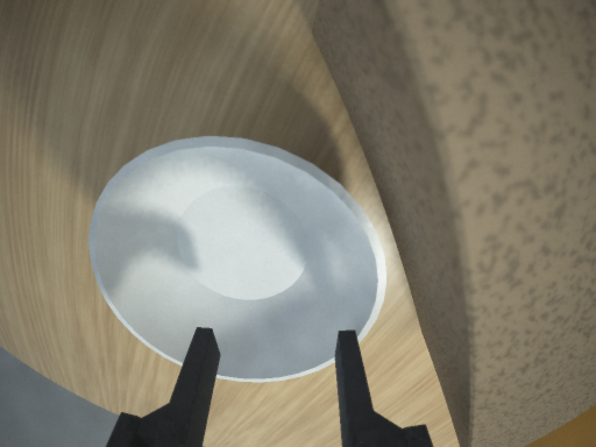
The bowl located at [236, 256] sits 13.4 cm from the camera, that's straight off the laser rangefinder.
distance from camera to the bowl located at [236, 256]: 13.4 cm.
